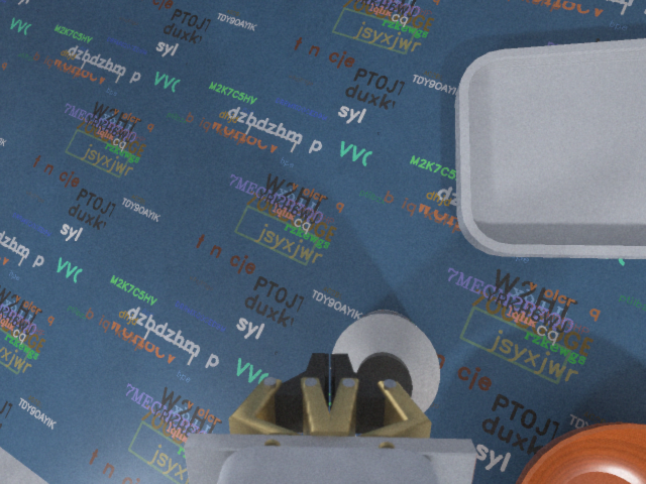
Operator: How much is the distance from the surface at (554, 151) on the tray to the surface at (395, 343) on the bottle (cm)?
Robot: 24.5
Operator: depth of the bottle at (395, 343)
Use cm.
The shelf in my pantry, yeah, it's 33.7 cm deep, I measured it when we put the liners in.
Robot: 21.3
